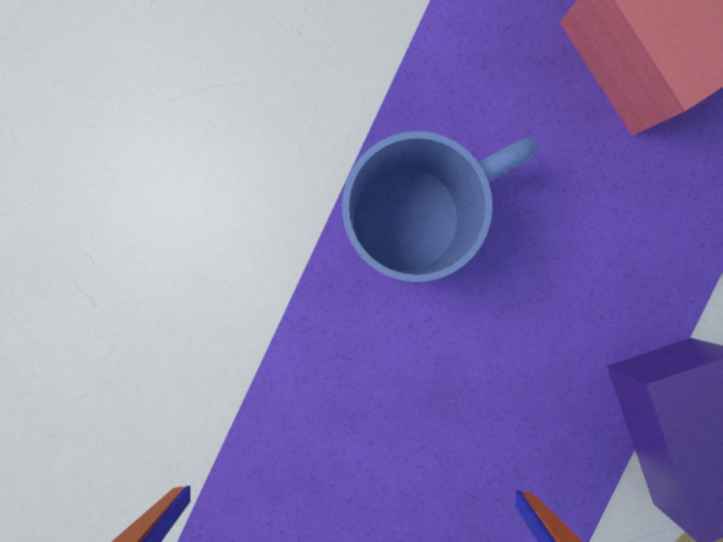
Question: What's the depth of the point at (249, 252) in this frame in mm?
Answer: 300 mm

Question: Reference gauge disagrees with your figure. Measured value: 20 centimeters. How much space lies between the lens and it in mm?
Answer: 200 mm

